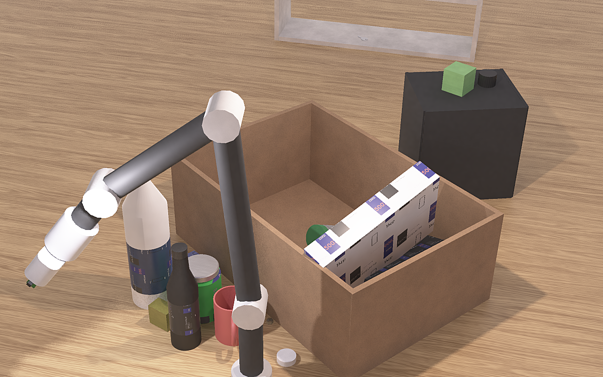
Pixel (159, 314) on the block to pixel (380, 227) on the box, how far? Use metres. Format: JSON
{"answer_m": 0.47}
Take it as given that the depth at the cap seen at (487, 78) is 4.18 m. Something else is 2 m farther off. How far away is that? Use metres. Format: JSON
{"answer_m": 6.18}
